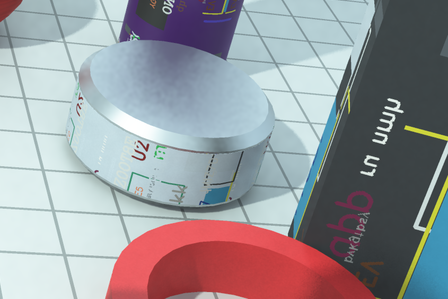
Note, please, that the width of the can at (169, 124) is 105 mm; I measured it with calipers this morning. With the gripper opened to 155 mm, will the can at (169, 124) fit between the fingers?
yes

